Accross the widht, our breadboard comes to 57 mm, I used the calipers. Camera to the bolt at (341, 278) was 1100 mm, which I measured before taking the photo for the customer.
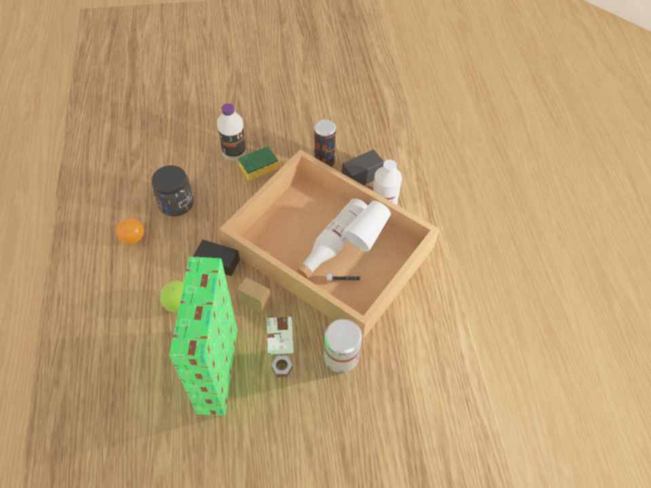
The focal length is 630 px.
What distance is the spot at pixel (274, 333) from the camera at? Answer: 1054 mm.
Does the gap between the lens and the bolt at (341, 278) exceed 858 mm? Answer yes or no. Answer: Yes.
